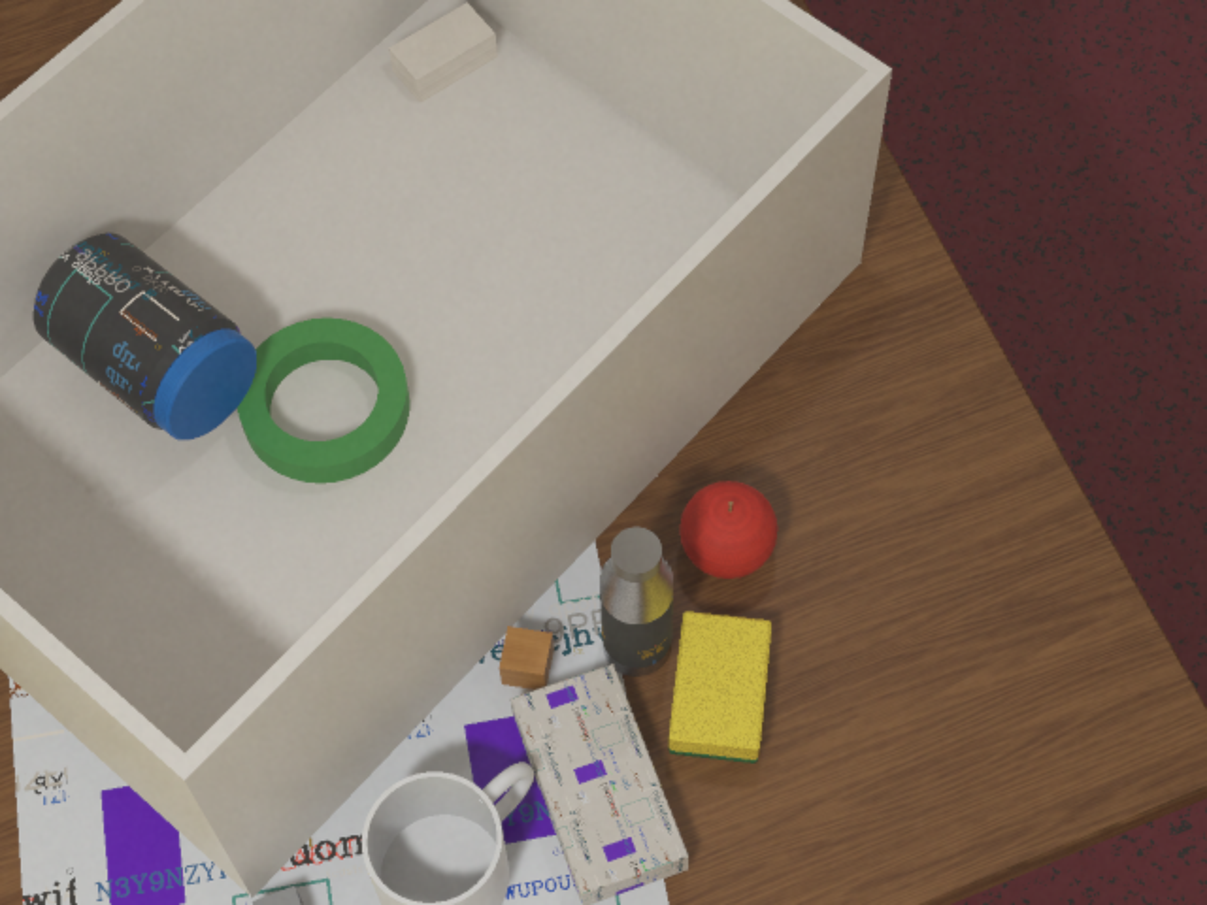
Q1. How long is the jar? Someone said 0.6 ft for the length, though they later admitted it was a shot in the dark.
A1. 0.5 ft.

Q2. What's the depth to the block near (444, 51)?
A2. 5.2 ft.

